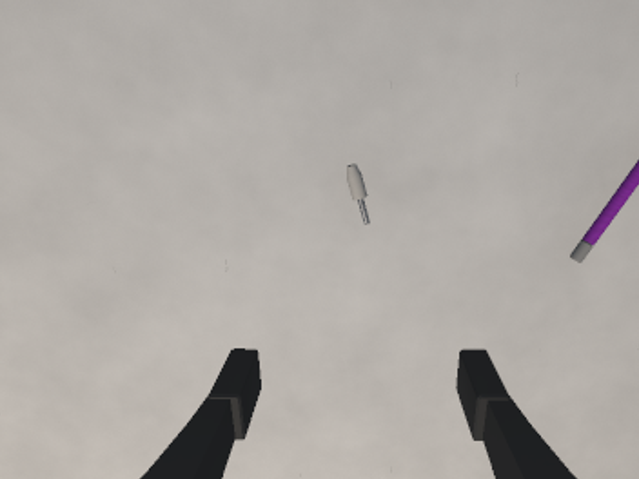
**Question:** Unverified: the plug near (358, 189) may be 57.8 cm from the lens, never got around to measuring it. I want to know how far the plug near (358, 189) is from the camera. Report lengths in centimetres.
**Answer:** 26.8 cm

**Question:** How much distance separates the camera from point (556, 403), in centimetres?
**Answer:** 32 cm

